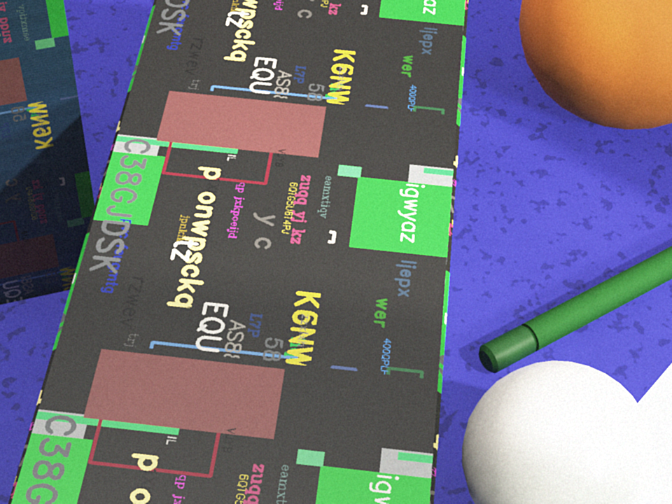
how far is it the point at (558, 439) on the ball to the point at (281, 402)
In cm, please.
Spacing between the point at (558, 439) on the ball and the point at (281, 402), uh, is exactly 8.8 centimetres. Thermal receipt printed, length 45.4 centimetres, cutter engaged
8.8 centimetres
